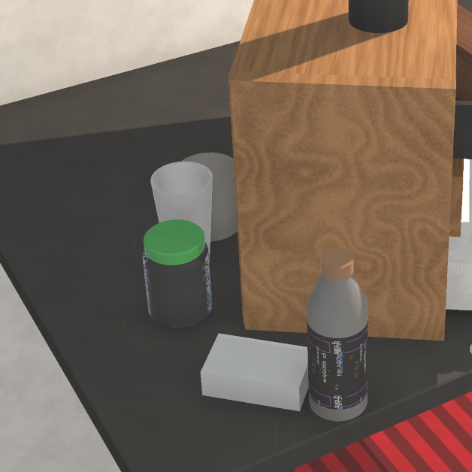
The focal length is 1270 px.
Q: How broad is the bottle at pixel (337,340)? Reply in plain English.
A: The true width of the bottle at pixel (337,340) is 6 cm.
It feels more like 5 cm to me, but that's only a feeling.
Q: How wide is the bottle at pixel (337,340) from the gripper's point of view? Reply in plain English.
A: The span of the bottle at pixel (337,340) from edge to edge is 6 cm.
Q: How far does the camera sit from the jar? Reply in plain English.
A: Along the camera's viewing axis, the jar is 128 cm out.
